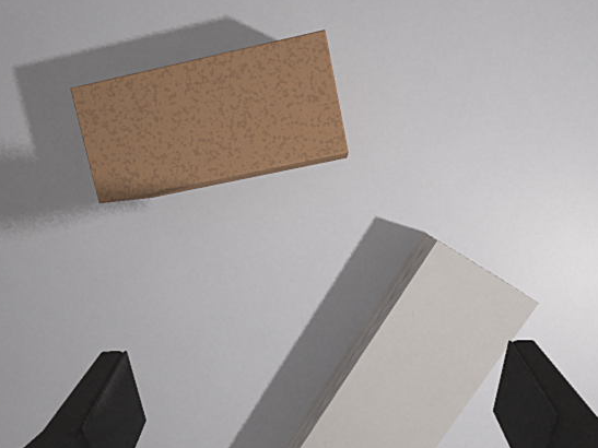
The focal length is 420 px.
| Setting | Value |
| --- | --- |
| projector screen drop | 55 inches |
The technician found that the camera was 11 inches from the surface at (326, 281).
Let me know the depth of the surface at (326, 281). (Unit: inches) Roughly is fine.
11 inches.
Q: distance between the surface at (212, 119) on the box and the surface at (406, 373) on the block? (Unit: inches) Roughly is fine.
7 inches.
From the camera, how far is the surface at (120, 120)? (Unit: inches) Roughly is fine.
8 inches.
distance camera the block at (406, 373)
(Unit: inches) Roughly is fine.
10 inches.
